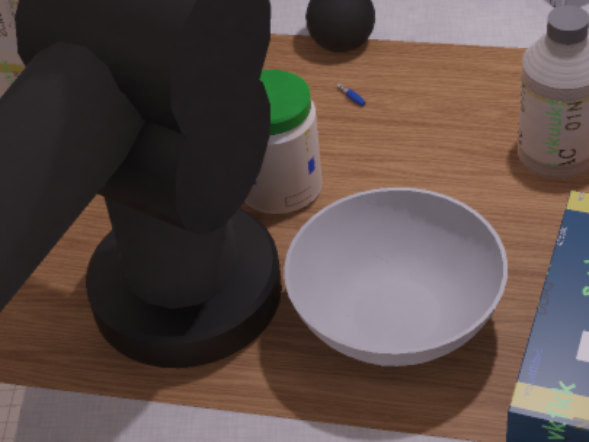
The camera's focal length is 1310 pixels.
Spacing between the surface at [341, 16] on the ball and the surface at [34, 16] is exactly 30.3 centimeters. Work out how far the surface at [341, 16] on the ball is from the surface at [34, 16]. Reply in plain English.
As the crow flies, the surface at [341, 16] on the ball to the surface at [34, 16] is 30.3 centimeters.
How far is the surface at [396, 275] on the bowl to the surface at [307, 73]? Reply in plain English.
The straight-line distance between the surface at [396, 275] on the bowl and the surface at [307, 73] is 19.7 centimeters.
